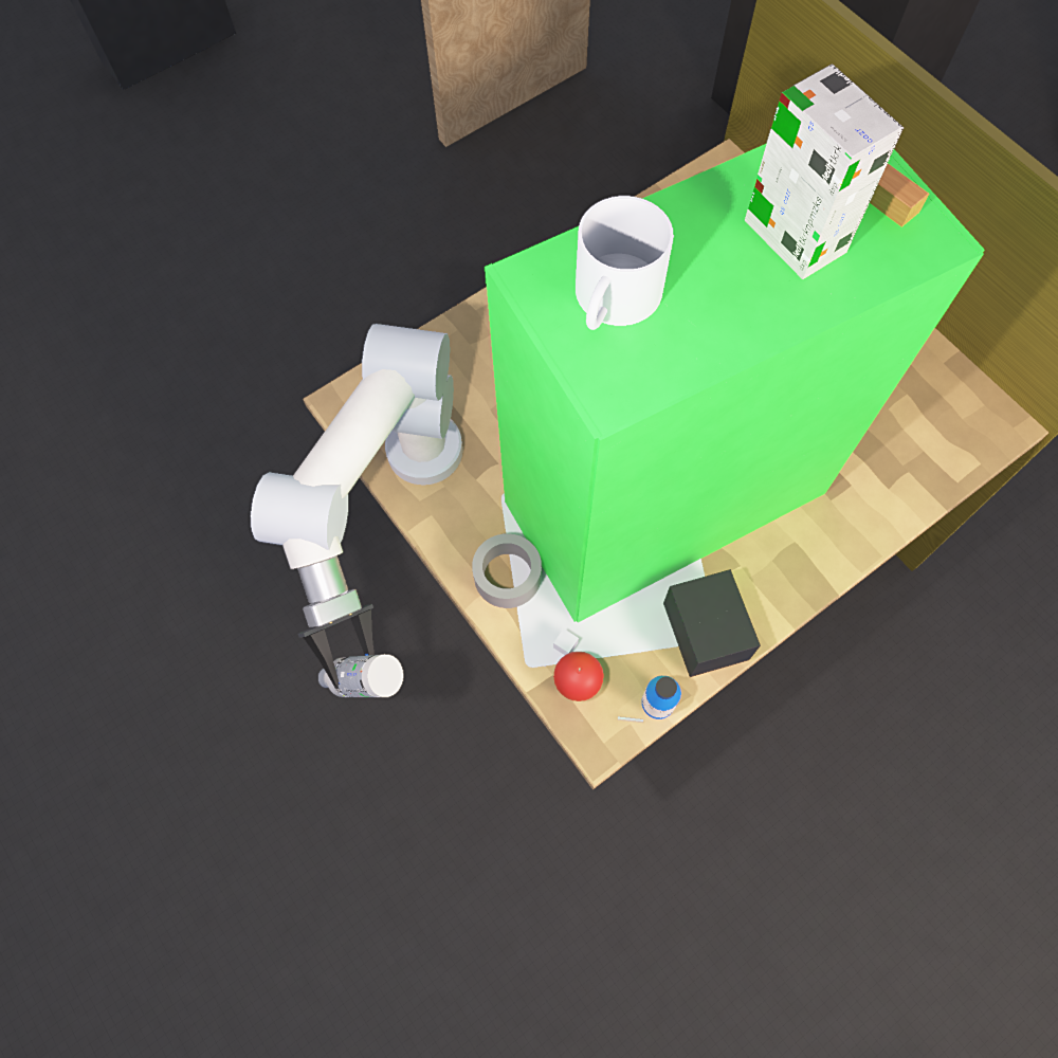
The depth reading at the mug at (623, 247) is 99.6 cm.
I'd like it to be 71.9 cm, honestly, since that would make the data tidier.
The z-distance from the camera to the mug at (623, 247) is 99.6 cm.
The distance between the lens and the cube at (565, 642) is 144.4 cm.
